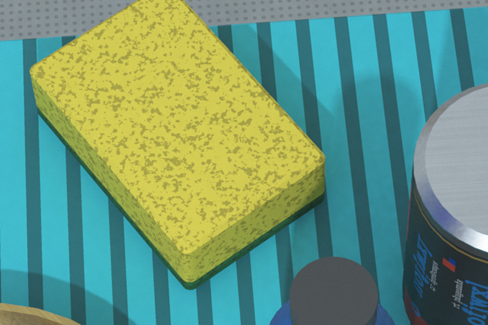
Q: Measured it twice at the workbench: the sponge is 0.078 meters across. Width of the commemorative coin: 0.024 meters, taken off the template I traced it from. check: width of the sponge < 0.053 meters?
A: no
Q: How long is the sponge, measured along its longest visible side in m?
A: 0.115
